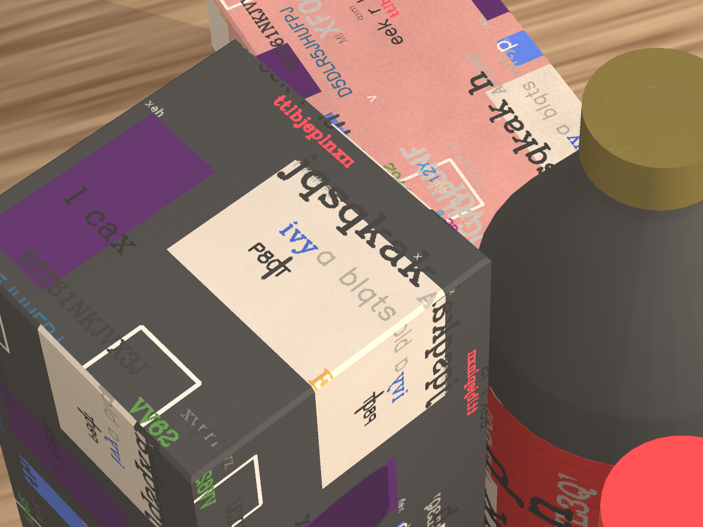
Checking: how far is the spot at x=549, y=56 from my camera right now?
roughly 71.7 cm
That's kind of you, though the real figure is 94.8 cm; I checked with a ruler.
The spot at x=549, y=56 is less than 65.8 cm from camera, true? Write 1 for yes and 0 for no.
0
